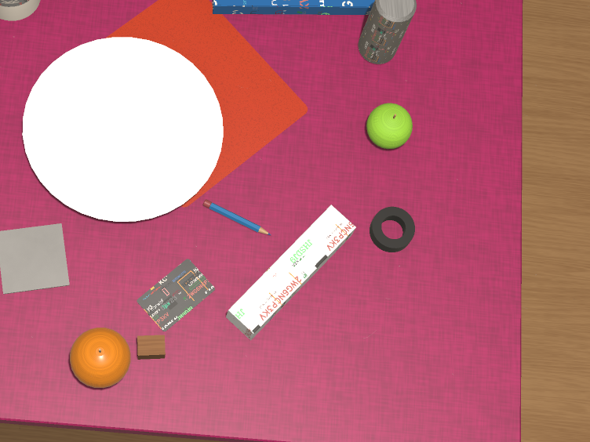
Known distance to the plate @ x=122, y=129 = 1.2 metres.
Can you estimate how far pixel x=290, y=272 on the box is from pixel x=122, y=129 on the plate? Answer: Straight line: 0.2 metres.
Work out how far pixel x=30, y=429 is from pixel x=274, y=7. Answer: 0.7 metres
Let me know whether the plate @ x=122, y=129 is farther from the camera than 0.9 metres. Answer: yes
